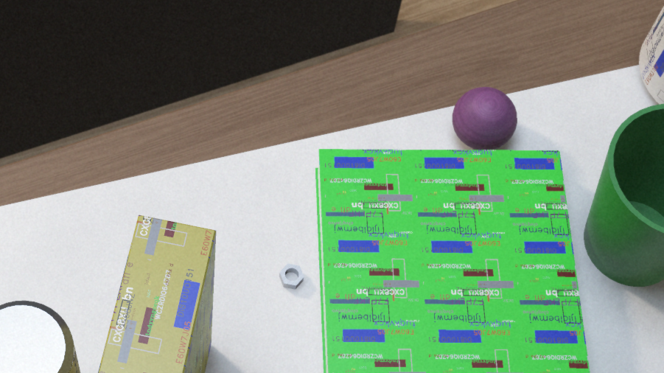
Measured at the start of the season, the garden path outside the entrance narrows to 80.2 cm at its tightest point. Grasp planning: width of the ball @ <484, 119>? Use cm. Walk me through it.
Distance from the camera: about 84.5 cm
Edge pixels: (452, 118), (516, 118)
Size in the image = 516 - 452 = 64 px
Focal length: about 1370 px
True size = distance from the camera * size in the image / focal length = 84.5 * 64 / 1370 = 3.9 cm
